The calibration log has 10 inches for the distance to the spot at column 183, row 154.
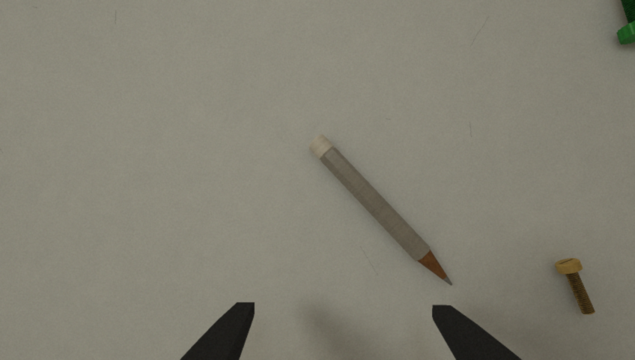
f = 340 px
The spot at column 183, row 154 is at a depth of 10 inches.
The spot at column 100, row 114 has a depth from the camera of 10 inches.
